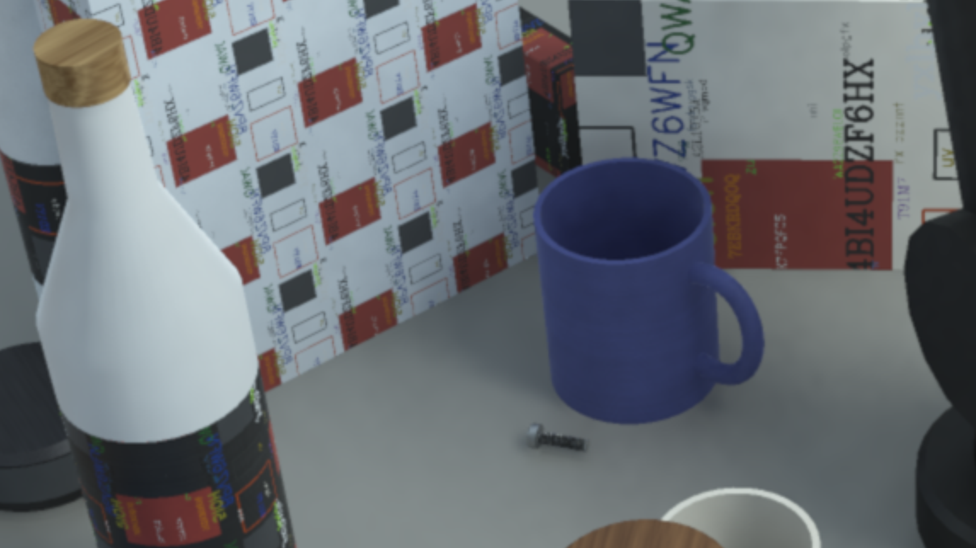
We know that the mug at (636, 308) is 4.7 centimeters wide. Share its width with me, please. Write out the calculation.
Real size ≈ 4.7 cm (your figure)
No estimate is needed, so the answer is 4.7 cm.
